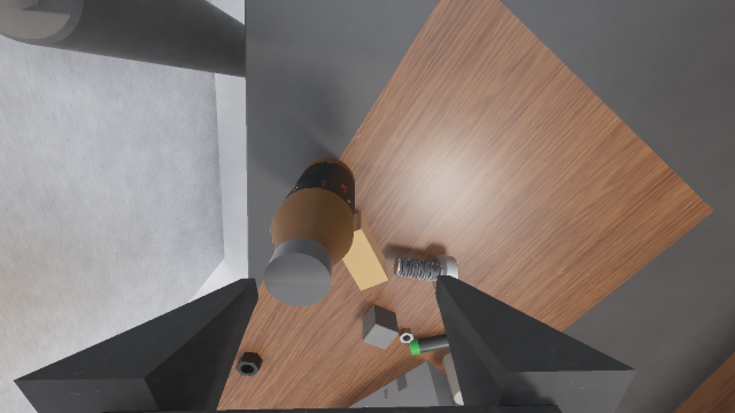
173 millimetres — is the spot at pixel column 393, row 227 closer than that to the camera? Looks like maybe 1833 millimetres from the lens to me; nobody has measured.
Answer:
No
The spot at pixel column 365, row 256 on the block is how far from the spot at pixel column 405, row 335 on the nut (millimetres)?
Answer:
It's about 159 millimetres.
